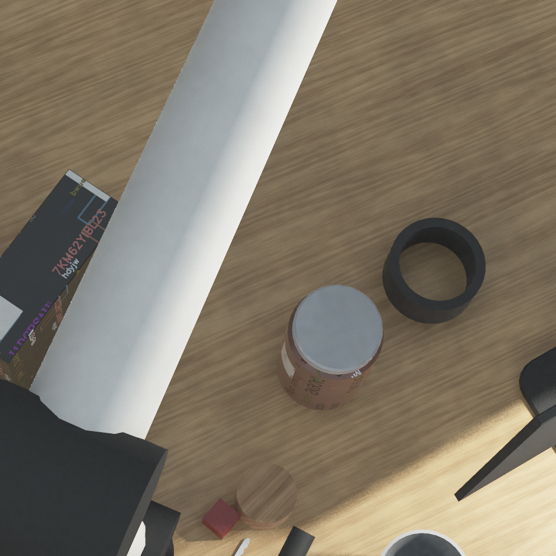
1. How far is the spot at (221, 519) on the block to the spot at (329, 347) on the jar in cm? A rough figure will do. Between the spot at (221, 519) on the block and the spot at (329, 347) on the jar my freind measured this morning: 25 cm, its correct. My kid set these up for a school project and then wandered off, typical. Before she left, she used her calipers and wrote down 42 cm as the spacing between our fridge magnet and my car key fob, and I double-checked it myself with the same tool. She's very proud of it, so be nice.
25 cm.
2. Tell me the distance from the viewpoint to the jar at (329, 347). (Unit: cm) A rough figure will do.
183 cm.
